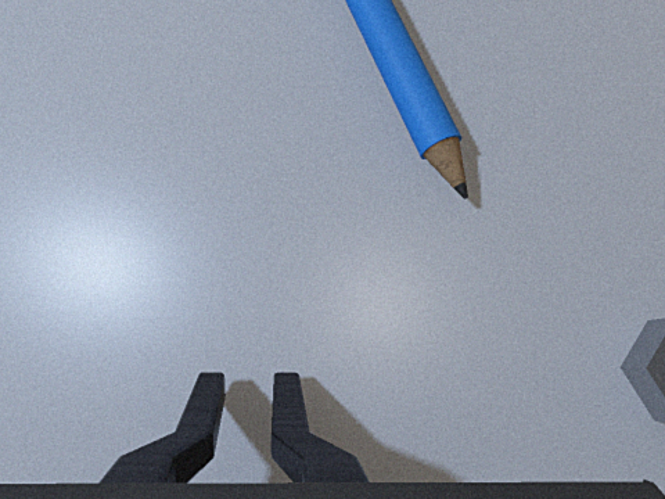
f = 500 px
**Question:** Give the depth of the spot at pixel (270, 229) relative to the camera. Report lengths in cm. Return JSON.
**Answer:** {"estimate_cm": 15.5}

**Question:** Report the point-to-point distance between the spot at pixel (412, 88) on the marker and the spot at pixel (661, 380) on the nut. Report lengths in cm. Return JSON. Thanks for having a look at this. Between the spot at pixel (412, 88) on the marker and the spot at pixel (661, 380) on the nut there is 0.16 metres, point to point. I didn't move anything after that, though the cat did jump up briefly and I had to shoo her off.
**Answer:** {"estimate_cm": 16}

